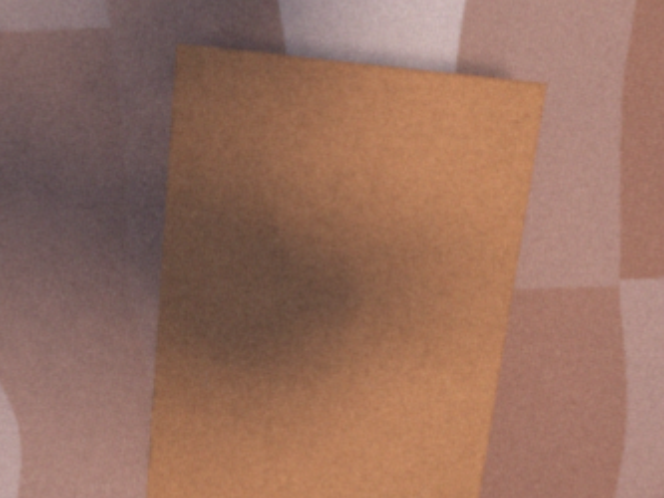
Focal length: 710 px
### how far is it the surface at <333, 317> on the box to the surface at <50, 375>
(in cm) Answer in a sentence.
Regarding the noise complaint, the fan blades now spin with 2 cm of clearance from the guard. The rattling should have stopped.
Measured in 3D, the distance from the surface at <333, 317> on the box to the surface at <50, 375> is 10 cm.

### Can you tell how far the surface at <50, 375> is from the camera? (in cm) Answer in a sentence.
Seen from the camera, the surface at <50, 375> lies at a depth of 23 cm.

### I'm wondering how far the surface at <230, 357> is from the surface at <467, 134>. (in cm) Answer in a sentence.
From the surface at <467, 134> to the surface at <230, 357> it is 9 cm.

